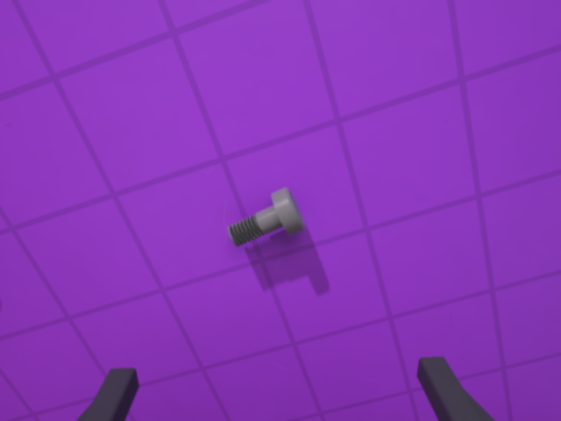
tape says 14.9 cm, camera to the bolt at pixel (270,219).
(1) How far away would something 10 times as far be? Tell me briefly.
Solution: That comes to 149 cm.
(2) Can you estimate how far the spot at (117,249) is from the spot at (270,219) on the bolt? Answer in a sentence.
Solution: Taking depth into account, the spot at (270,219) on the bolt and the spot at (117,249) are 7.7 cm apart.
